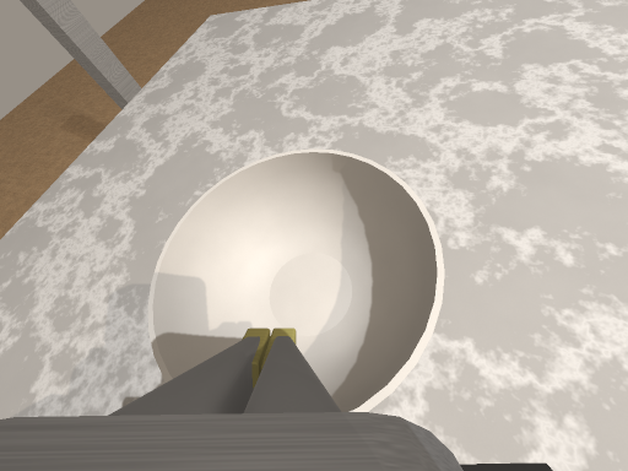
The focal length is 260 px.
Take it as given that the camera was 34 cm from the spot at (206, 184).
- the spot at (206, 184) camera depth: 34 cm
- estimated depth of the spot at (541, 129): 26.8 cm
